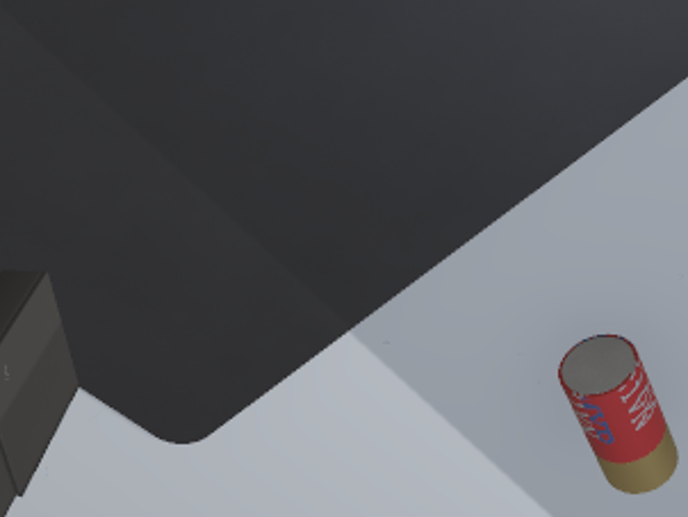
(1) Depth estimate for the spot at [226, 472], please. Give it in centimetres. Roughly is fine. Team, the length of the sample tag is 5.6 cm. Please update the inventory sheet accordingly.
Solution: 44 cm
